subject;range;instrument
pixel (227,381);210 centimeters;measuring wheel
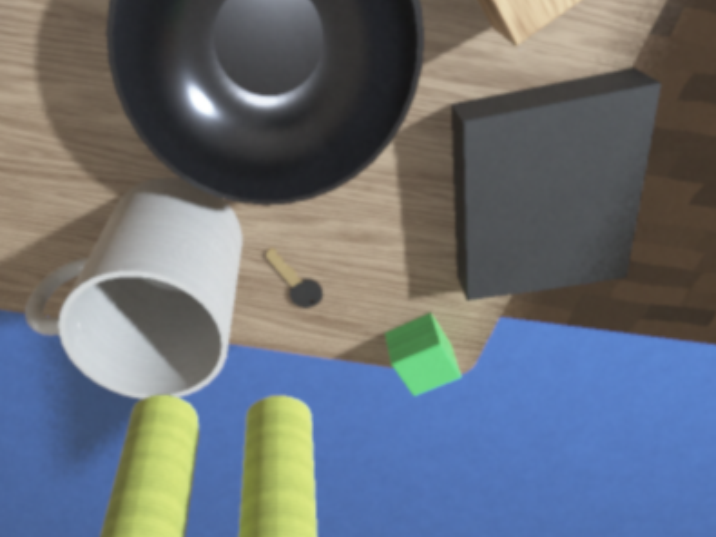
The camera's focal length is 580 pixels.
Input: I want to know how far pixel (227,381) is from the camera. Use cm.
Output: 210 centimeters
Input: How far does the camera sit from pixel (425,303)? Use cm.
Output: About 57.6 centimeters
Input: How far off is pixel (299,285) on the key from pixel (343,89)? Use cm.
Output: About 18.7 centimeters
